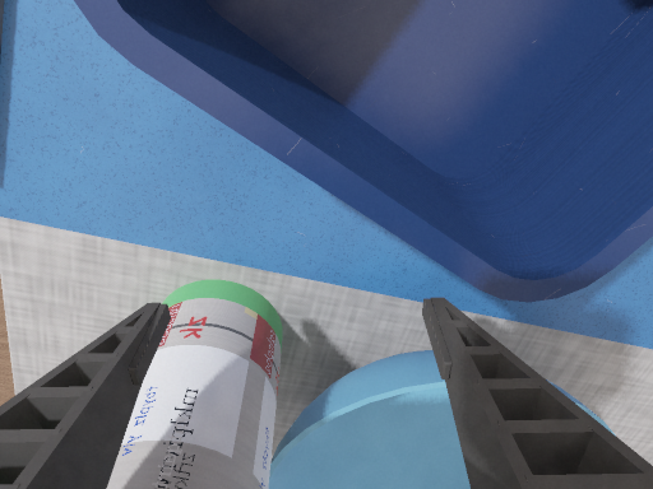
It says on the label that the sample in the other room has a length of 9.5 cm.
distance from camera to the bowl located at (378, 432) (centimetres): 26.5
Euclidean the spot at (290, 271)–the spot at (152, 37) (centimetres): 13.5
